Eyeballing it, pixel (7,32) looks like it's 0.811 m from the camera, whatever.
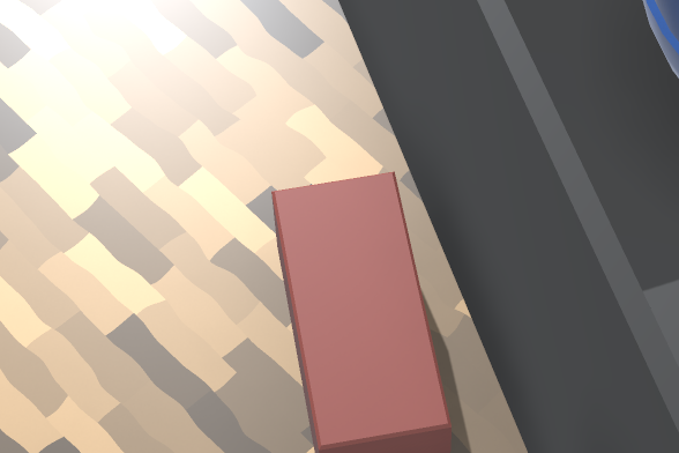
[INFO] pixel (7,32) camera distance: 0.759 m
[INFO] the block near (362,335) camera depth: 0.643 m
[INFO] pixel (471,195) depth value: 0.631 m
